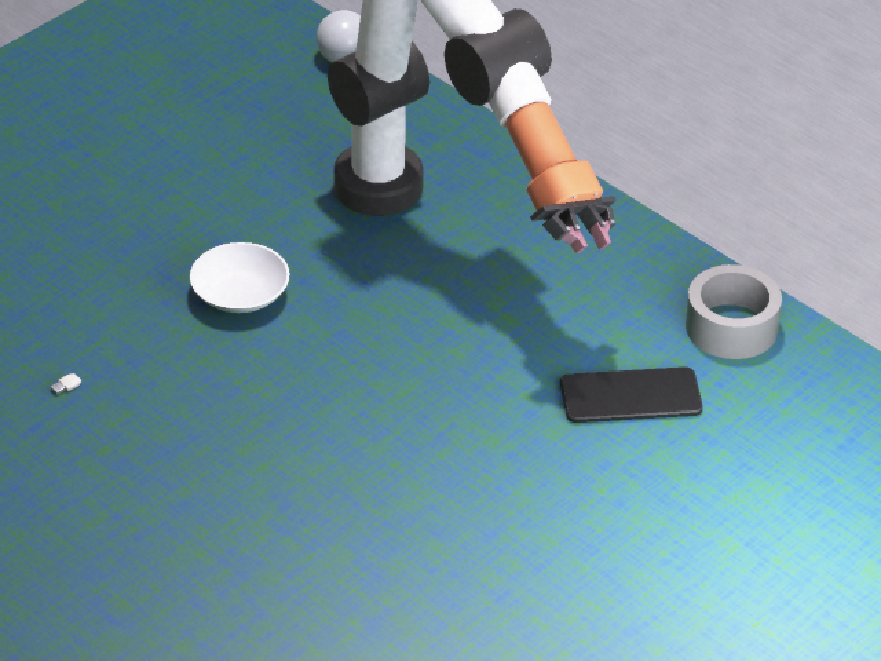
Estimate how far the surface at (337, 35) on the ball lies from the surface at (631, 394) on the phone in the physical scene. Approximately 2.2 feet
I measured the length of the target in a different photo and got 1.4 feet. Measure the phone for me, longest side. Approximately 0.5 feet
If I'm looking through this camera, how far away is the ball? Approximately 12.1 feet
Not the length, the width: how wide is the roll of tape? Approximately 0.3 feet
